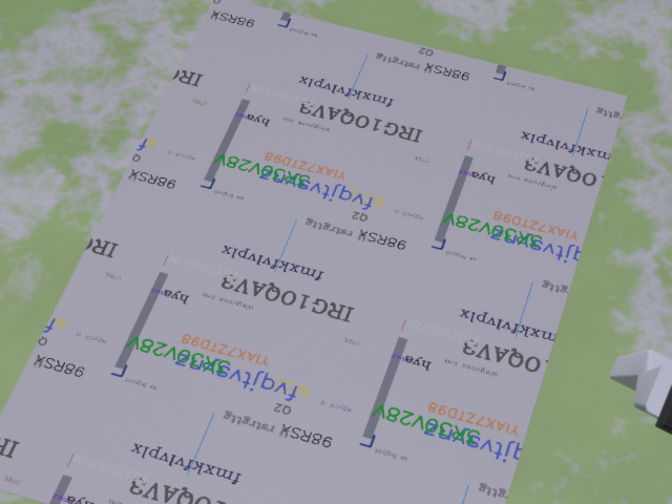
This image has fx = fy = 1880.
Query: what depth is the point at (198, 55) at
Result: 35.9 in
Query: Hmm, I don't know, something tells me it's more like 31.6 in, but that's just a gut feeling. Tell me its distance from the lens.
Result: 35.9 in
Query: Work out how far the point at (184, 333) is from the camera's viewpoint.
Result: 31.9 in
